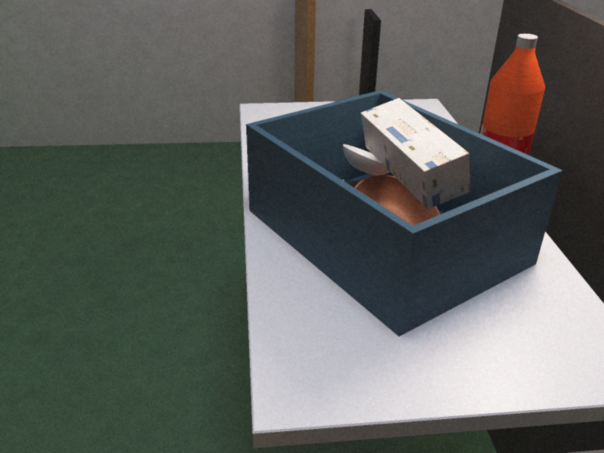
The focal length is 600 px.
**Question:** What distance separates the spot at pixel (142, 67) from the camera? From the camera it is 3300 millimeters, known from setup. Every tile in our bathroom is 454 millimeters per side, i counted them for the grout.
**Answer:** 3300 millimeters

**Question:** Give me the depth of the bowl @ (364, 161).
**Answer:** 1067 millimeters

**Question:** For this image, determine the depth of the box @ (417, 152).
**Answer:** 947 millimeters

